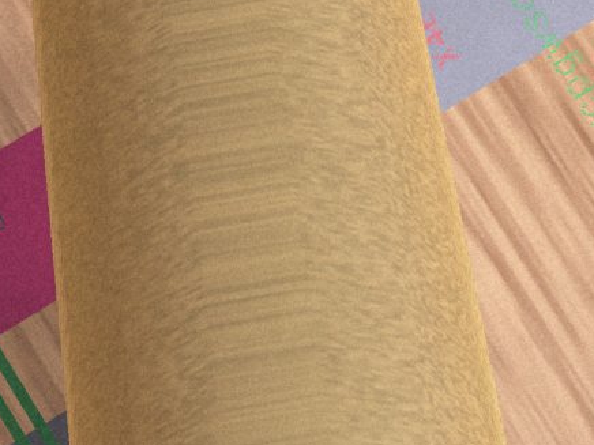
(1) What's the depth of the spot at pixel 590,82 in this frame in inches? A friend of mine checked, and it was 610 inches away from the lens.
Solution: About 30.4 inches, going by the photo. Is 610 inches a typo?
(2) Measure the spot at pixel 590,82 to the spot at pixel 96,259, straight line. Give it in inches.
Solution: 15.9 inches
